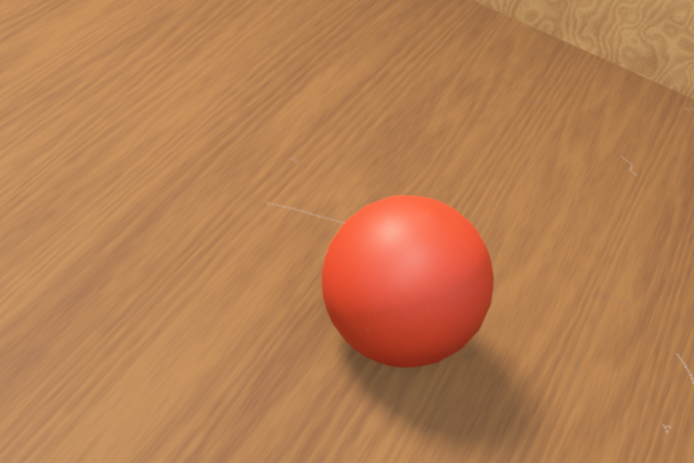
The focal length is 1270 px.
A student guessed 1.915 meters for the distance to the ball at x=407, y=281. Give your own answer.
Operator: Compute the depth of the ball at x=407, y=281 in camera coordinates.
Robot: I'd say 0.296 meters.
